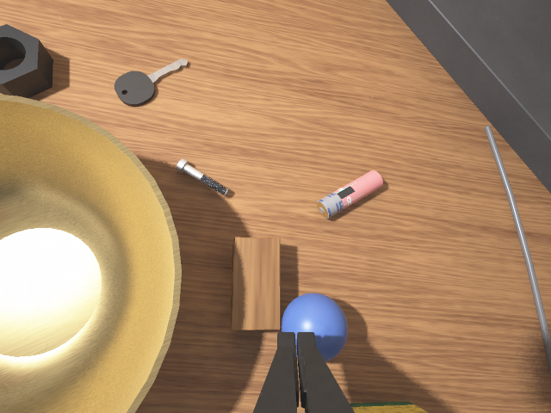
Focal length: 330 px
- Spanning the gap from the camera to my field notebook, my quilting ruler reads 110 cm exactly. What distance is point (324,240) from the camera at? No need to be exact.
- 24 cm
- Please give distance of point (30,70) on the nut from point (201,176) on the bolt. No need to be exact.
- 12 cm
